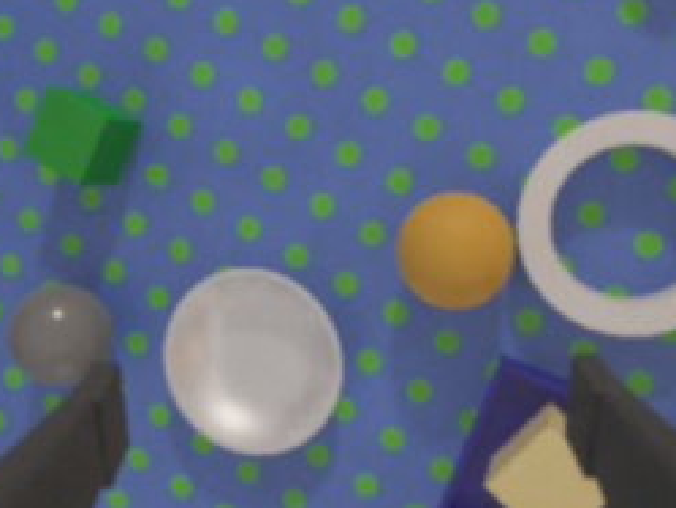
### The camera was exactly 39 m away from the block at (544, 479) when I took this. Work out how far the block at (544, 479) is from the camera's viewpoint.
39 m can't be right. It looks like about 39 cm.

